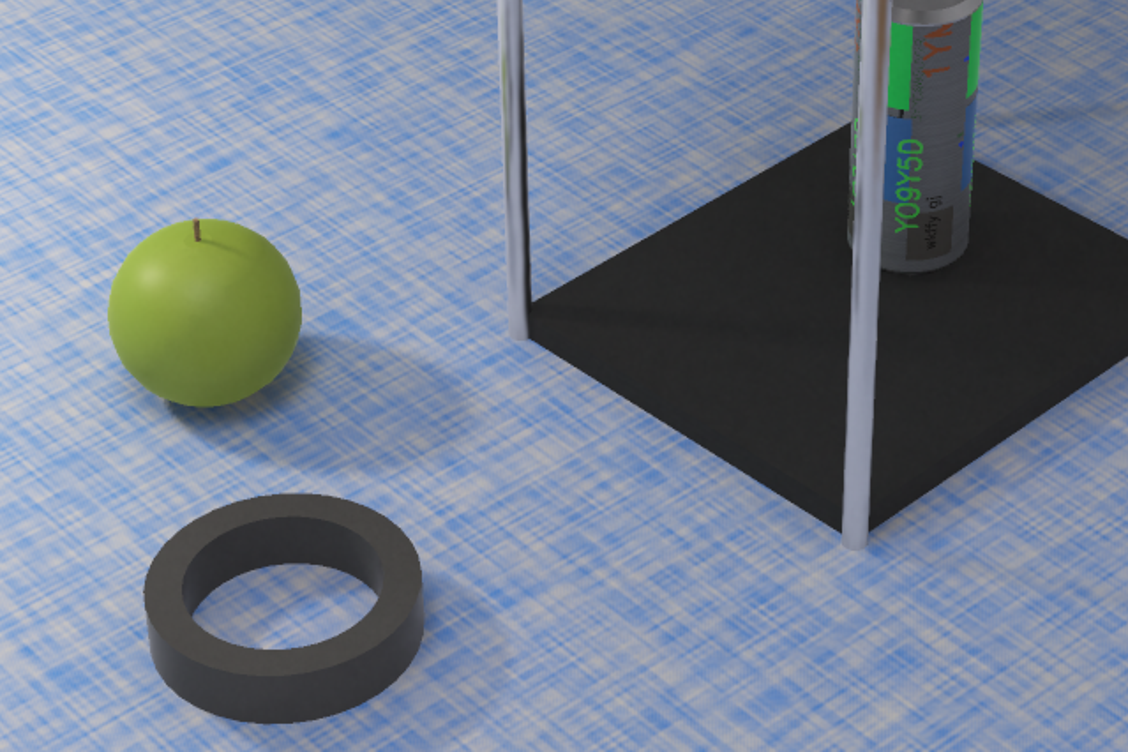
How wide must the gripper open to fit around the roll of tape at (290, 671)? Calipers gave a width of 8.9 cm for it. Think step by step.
Physical size = 8.9 cm (given)
So the width is 8.9 cm.
